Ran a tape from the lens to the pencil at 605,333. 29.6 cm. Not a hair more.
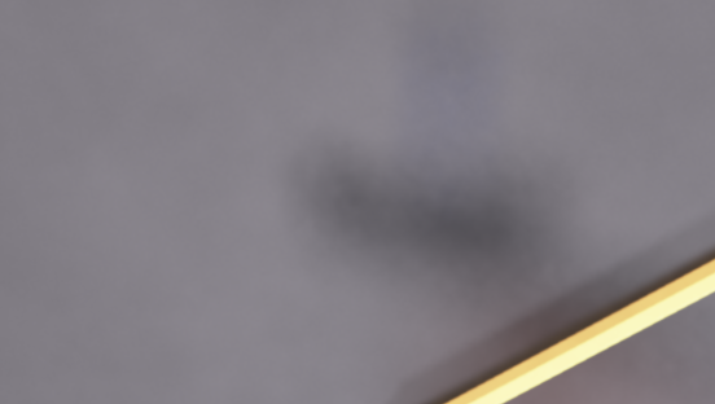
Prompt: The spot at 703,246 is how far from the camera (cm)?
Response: 29.5 centimeters

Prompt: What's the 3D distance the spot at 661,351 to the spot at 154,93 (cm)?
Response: 22.5 centimeters

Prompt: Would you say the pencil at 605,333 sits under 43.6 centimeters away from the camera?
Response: Yes

